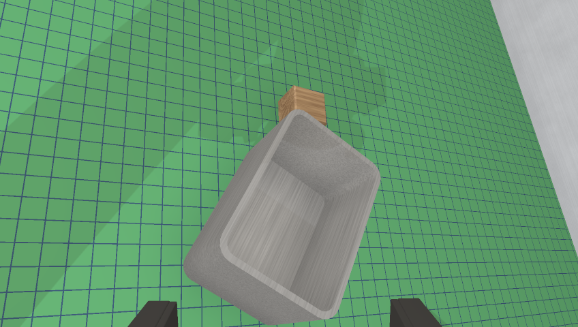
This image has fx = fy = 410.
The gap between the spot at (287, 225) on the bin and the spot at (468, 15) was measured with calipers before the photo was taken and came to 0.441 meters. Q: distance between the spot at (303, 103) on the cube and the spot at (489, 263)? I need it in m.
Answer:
~0.245 meters
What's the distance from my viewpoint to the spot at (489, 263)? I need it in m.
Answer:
~0.399 meters
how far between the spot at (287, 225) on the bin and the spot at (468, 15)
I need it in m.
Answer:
0.441 meters
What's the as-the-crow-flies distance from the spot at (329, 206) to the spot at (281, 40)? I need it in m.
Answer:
~0.16 meters
